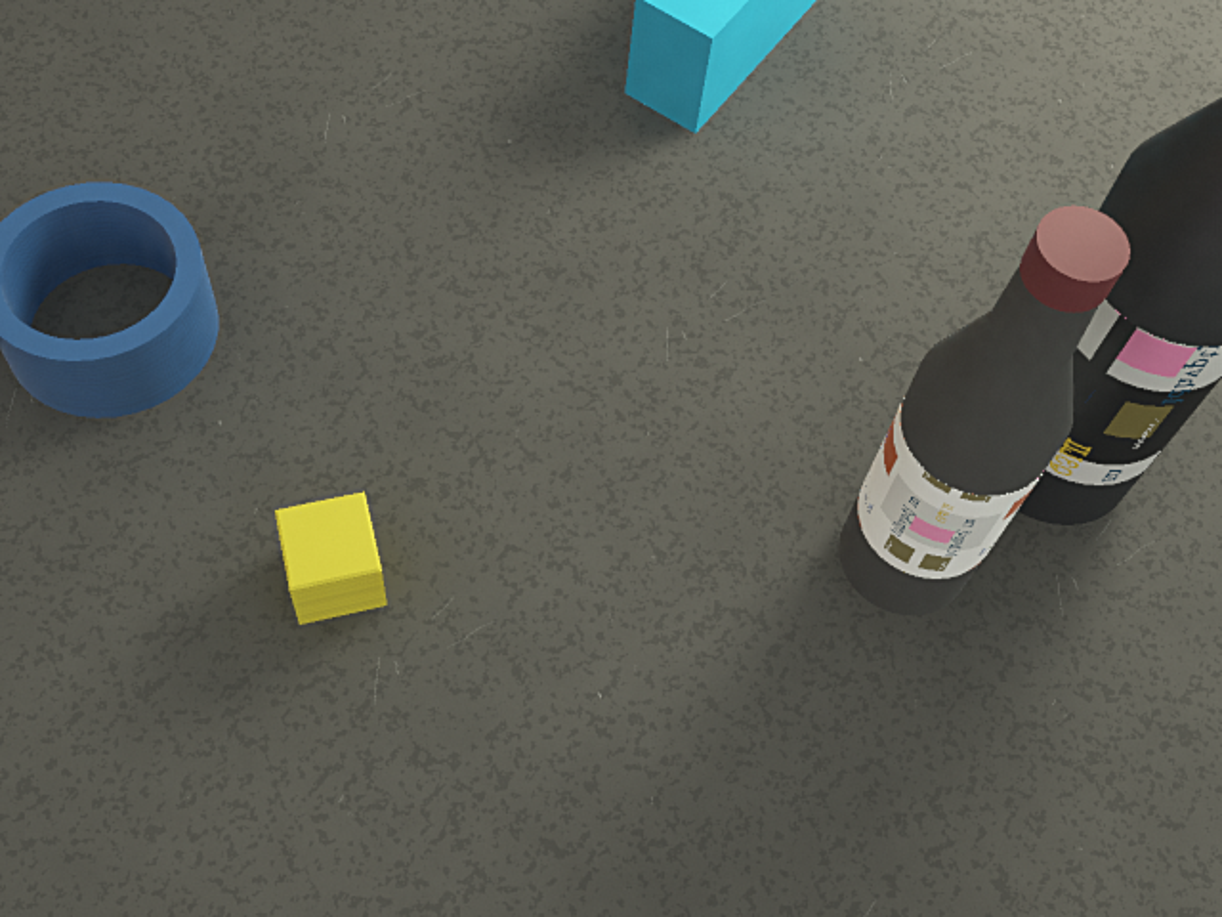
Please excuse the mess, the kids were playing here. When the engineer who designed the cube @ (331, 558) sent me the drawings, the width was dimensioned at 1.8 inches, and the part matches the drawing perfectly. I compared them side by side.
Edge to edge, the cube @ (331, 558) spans 1.8 inches.
